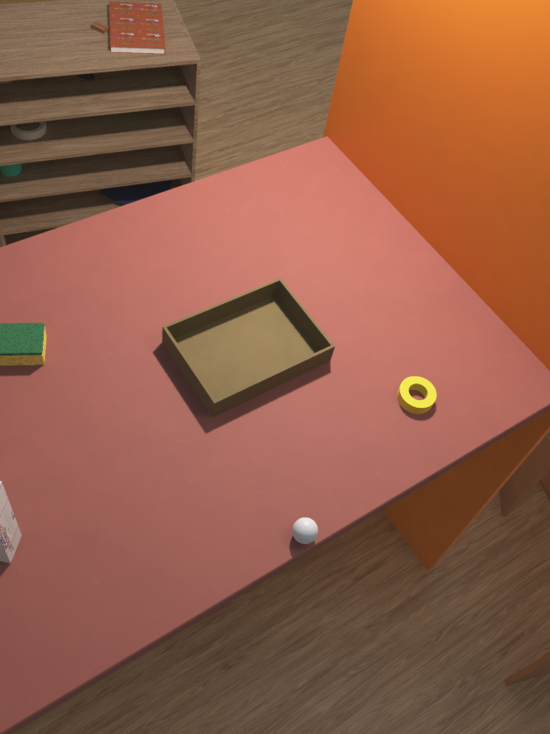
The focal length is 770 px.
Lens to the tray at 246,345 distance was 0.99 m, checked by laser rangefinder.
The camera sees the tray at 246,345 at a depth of 0.99 m.
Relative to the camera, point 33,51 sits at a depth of 1.52 m.
